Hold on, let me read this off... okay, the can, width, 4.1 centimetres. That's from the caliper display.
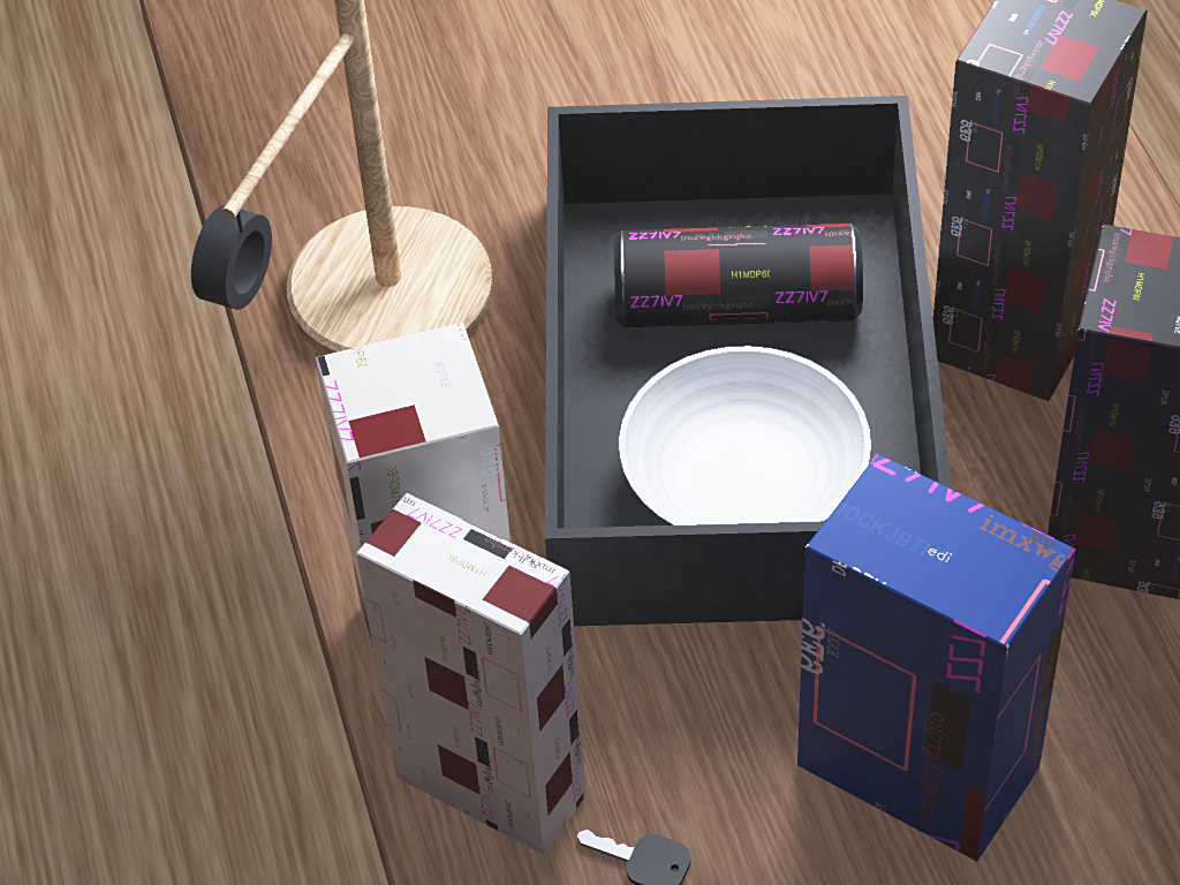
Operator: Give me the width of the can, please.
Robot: 4.1 centimetres
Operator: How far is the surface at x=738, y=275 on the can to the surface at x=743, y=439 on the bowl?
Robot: 7.1 centimetres
